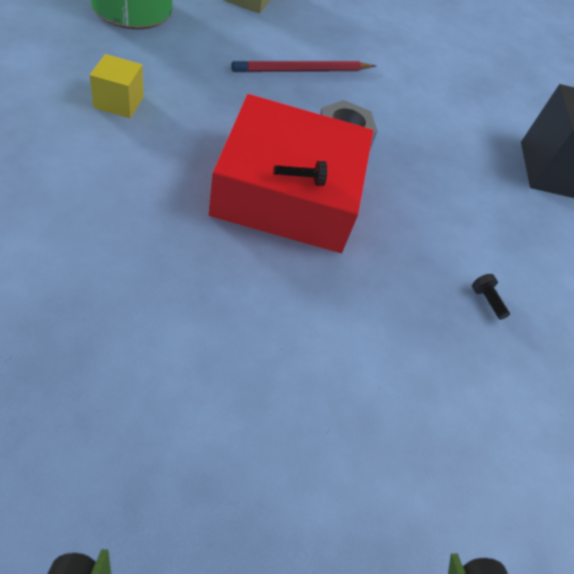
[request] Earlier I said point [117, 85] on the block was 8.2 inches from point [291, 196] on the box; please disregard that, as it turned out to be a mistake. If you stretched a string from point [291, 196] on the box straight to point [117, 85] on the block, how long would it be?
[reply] 5.9 inches
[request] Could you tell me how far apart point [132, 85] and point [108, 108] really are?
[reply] 1 inch
